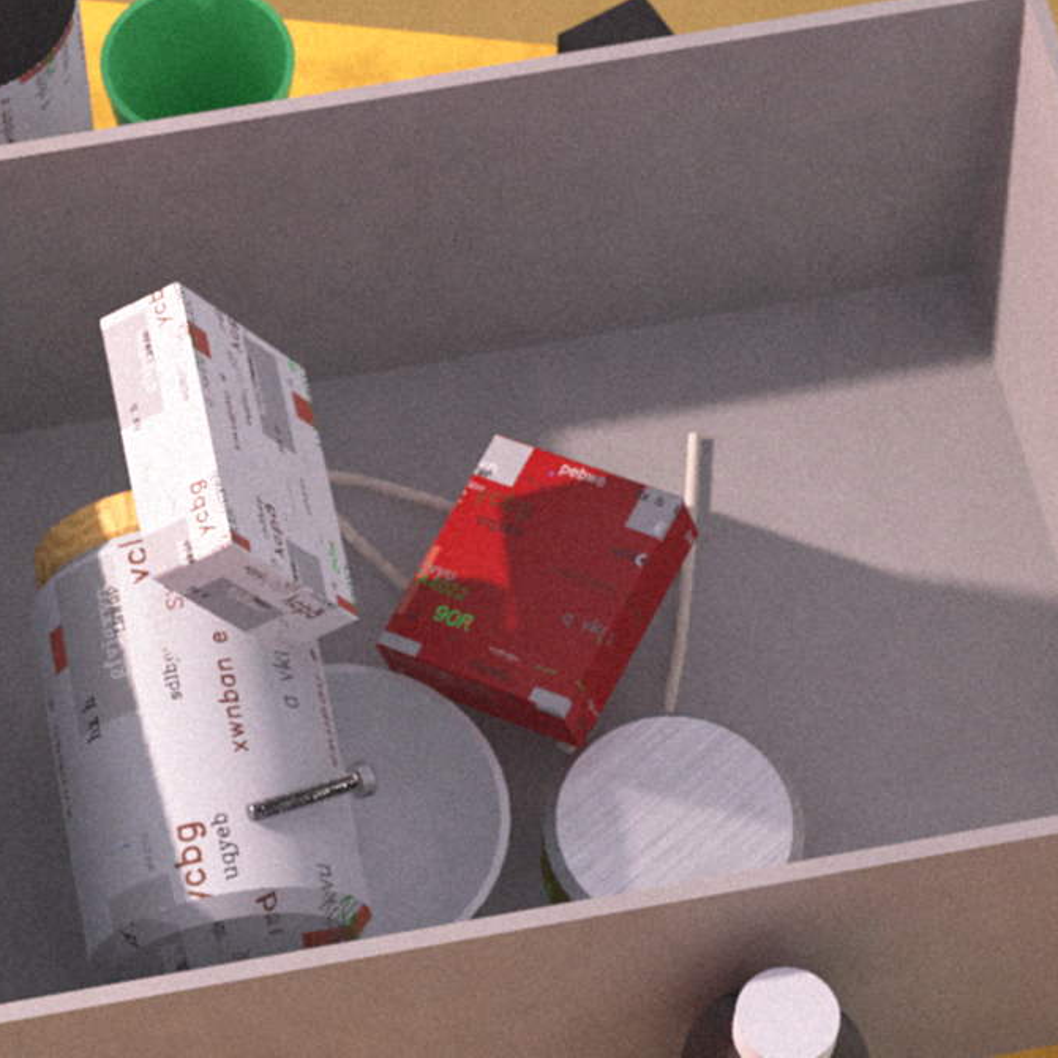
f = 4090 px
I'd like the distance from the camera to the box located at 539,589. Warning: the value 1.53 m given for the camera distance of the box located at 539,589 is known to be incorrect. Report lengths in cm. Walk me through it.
Physical size ~ 7.7 cm
Opposite edges: (441, 532), (639, 640)
Apparent size = sqrt((639 - 441)**2 + (640 - 532)**2) = 226 px
Distance = focal length * physical size / apparent size = 4090 * 7.7 / 226 = 139.3 cm
